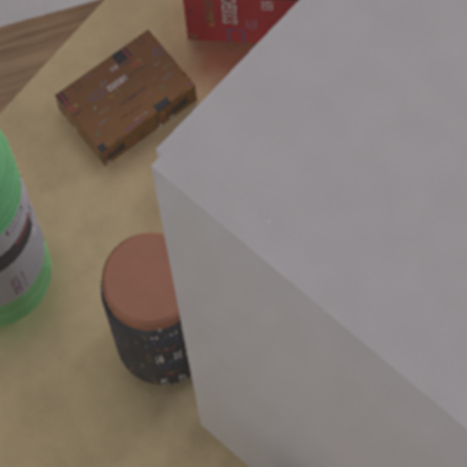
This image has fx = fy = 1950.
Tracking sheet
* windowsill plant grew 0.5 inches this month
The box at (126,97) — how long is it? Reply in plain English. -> It comes to about 3.1 inches.
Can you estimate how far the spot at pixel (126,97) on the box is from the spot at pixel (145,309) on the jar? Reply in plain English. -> 8.2 inches or so.
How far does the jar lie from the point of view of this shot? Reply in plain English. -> Maybe 43.9 inches.
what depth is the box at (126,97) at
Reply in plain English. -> I'd estimate 50.5 inches.
